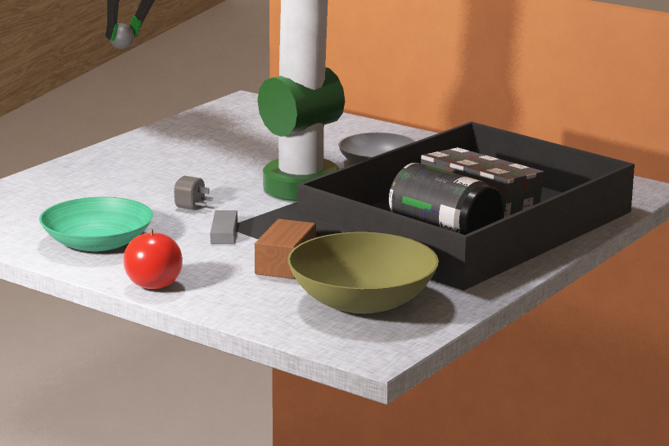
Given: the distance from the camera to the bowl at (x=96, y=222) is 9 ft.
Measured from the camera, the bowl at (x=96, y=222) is 9 ft away.
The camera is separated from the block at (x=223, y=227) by 9 ft.
